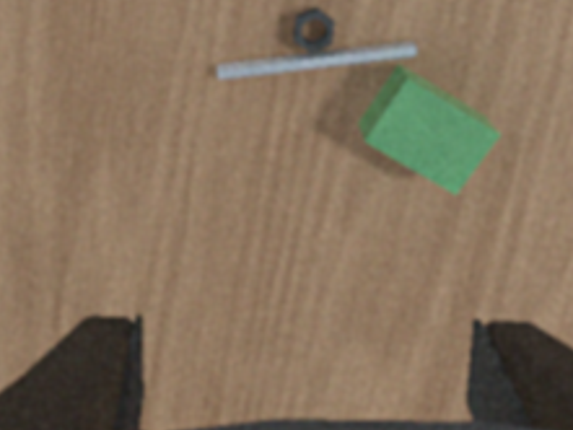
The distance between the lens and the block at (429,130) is 411 millimetres.
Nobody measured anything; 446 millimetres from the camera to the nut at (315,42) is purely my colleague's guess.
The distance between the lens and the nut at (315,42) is 415 millimetres.
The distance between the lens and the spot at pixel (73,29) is 413 millimetres.
